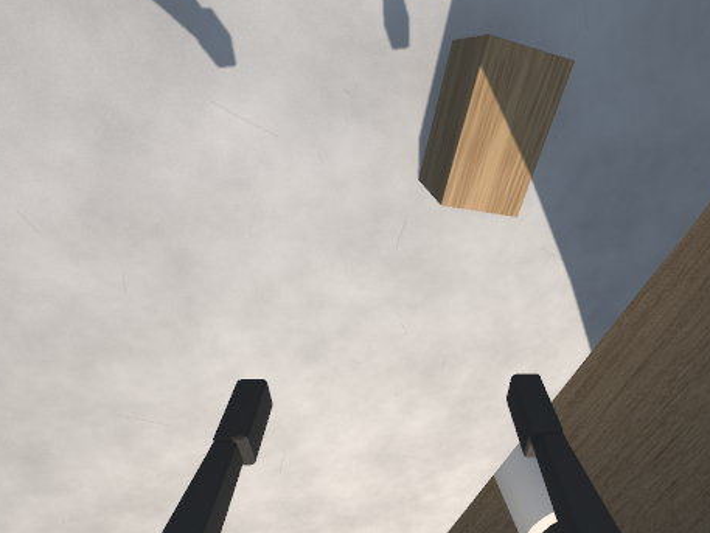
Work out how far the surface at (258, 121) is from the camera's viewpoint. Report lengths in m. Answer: 0.195 m
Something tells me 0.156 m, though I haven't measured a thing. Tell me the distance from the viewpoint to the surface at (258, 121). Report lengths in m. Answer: 0.195 m
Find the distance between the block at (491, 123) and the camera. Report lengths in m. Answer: 0.159 m
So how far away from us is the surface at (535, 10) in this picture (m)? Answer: 0.178 m
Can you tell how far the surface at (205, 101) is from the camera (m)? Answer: 0.189 m
